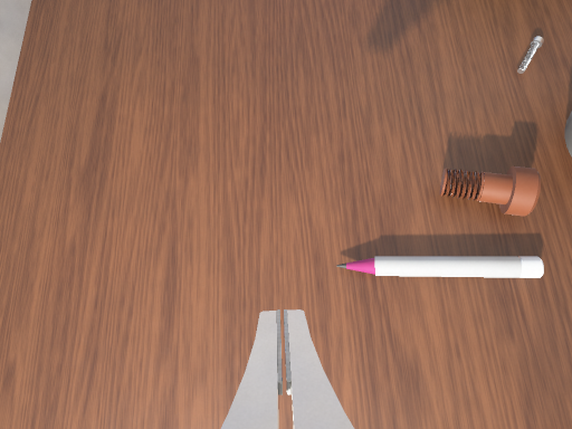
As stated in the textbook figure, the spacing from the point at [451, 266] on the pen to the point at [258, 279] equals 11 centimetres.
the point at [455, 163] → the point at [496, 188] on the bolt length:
3 centimetres
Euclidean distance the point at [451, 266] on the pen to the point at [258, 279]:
11 centimetres
